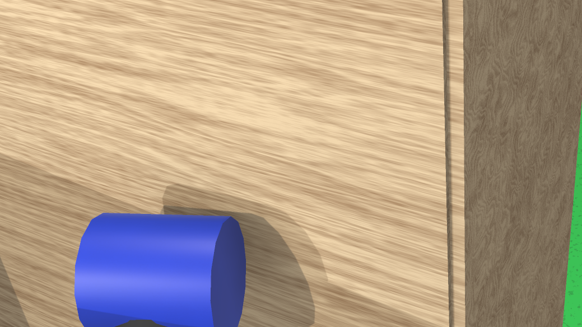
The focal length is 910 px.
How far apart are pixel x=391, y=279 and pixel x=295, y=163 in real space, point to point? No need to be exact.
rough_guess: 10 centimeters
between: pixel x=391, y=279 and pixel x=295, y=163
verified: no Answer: roughly 9 centimeters
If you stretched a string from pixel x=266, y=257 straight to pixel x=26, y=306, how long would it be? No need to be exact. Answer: roughly 32 centimeters
